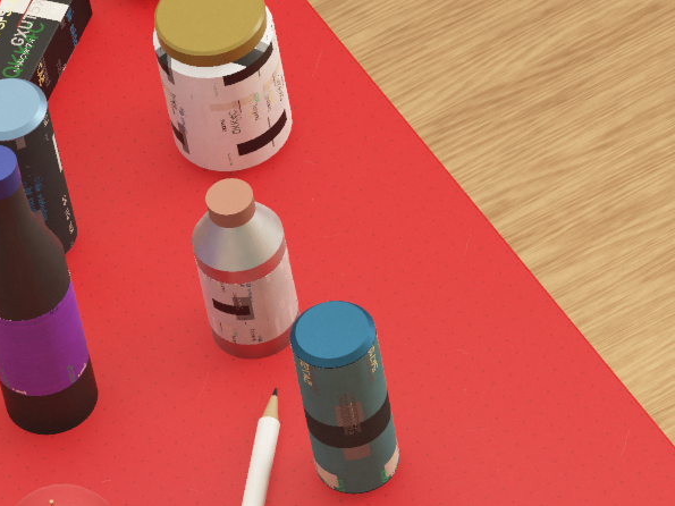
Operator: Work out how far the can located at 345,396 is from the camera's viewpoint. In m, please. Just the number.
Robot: 3.73
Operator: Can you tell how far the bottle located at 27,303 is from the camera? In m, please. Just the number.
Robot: 3.78
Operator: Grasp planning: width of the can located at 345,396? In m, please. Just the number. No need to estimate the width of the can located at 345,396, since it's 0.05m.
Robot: 0.05
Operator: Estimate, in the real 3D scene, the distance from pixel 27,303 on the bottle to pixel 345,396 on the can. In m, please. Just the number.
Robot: 0.2
